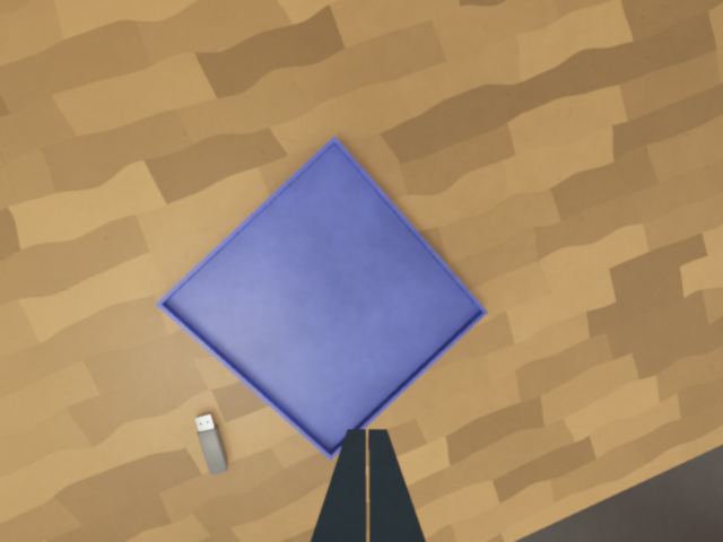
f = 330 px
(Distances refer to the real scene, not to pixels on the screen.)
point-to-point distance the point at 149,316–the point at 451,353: 24.2 cm
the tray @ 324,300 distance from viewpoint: 26.3 cm
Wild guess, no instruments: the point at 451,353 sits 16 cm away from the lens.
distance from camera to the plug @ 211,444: 26.2 cm
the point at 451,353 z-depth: 28.6 cm
